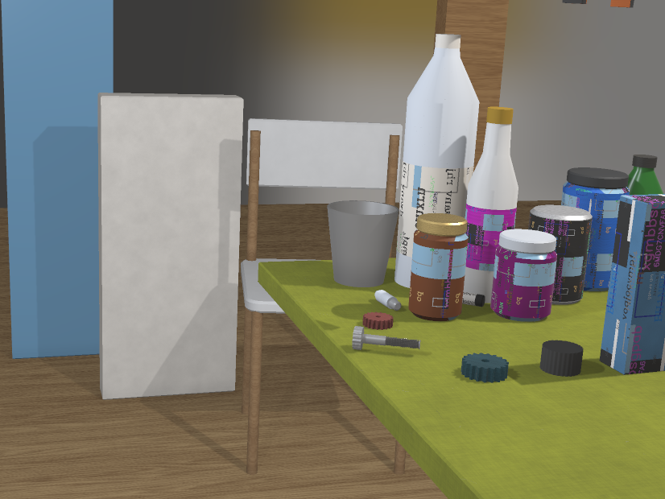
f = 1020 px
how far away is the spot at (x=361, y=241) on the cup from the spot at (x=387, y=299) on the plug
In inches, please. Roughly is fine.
around 4 inches
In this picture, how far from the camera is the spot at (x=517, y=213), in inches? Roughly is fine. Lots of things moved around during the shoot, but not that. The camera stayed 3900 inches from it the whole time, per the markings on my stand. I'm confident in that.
That 3900 inches doesn't fit this picture. I'd estimate 236 inches.
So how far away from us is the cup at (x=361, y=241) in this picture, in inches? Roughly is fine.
around 50 inches
